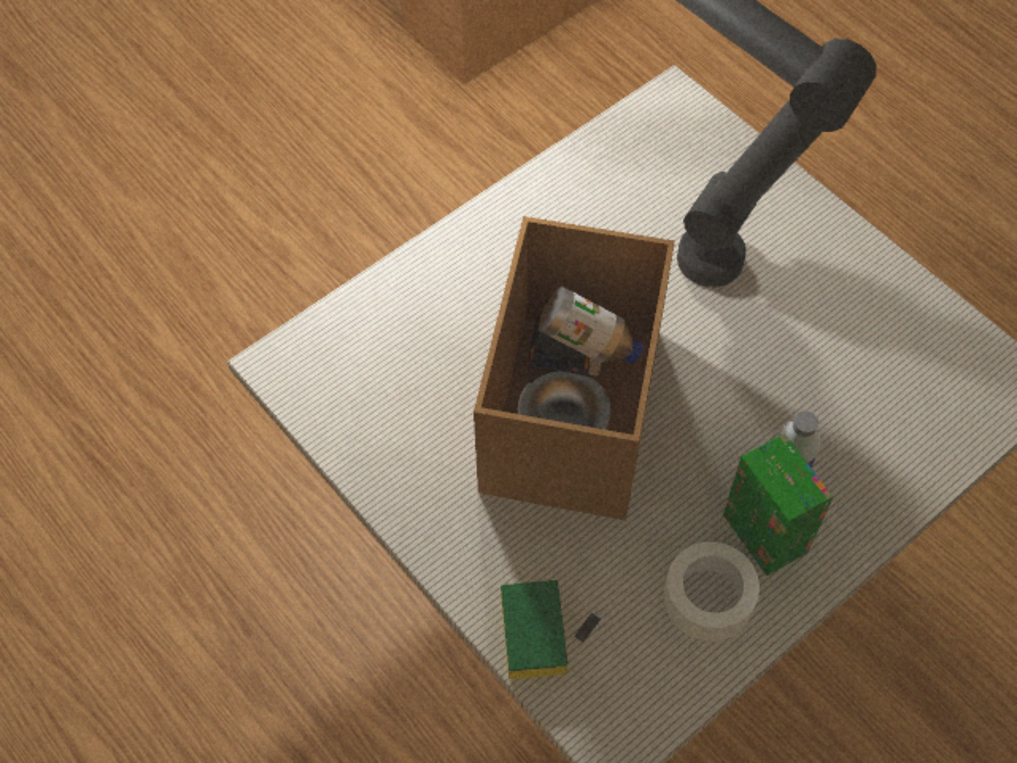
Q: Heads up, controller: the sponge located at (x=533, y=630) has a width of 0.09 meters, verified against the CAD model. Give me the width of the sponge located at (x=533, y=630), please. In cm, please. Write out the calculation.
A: True size ≈ 9.0 cm (given)
There's nothing to calculate: the width is 9.0 cm.
